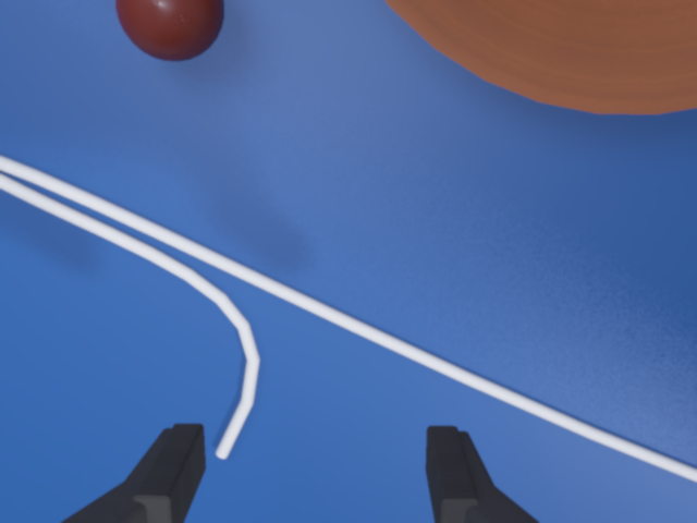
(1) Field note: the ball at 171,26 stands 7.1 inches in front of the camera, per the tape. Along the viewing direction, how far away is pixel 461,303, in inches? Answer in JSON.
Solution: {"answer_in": 9.1}
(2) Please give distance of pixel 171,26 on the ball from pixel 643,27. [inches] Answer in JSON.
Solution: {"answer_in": 5.1}
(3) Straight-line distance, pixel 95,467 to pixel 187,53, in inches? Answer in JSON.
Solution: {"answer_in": 6}
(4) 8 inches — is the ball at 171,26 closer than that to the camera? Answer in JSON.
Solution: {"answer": true}
